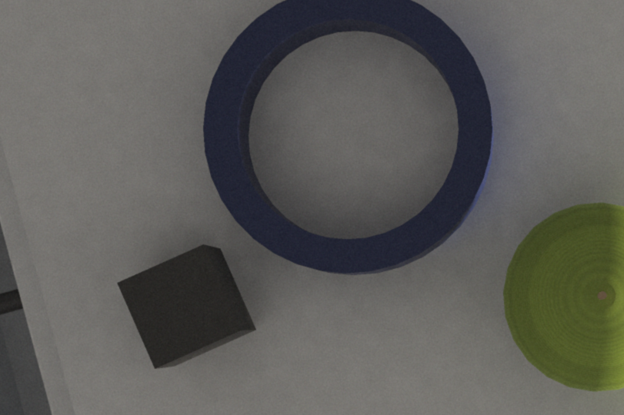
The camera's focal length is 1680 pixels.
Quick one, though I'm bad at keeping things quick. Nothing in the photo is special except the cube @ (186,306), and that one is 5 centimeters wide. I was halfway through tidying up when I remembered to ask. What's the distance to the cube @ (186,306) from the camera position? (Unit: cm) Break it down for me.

True size ≈ 5.0 cm, as given
Edges: (137, 328), (235, 284)
Size in the image = sqrt((235 - 137)^2 + (328 - 284)^2) = 107 px
Depth = focal length * true size / size in the image = 1680 * 5.0 / 107 = 78.5 cm
